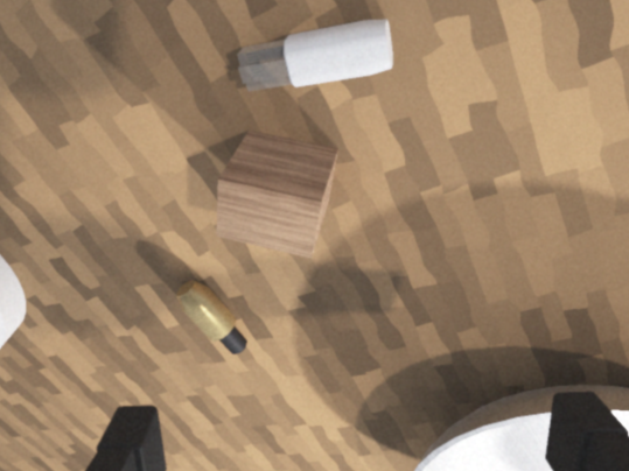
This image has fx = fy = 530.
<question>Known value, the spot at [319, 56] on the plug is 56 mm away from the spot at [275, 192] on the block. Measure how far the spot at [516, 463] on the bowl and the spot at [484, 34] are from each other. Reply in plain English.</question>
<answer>Straight line: 286 mm.</answer>
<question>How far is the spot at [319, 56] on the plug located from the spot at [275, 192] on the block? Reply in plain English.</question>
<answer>I get 56 mm.</answer>
